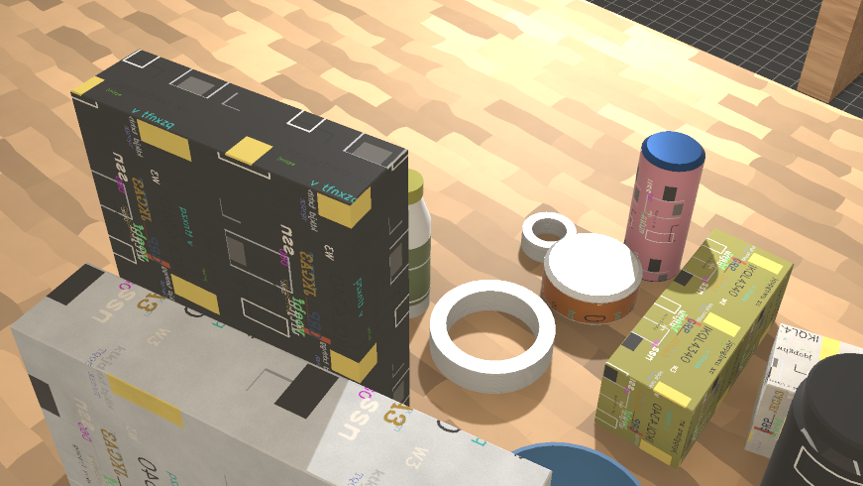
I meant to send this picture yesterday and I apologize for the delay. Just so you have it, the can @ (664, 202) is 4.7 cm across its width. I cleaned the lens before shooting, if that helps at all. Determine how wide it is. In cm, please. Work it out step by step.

Physical size ≈ 4.7 cm (your figure)
There's nothing to calculate: the width is 4.7 cm.
